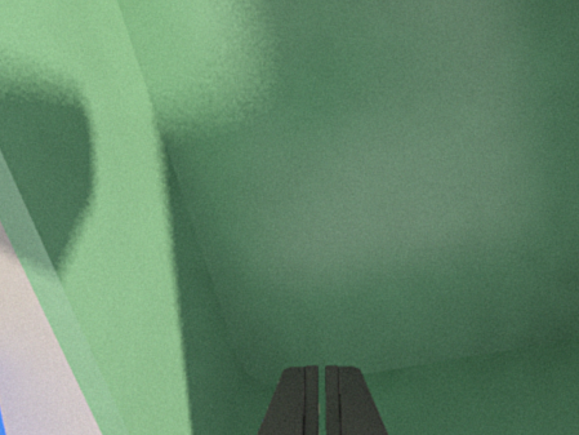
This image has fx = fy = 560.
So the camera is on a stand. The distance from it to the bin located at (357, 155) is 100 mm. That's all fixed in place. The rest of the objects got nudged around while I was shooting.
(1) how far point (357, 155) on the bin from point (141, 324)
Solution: 46 mm
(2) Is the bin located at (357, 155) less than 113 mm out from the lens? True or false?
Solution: true
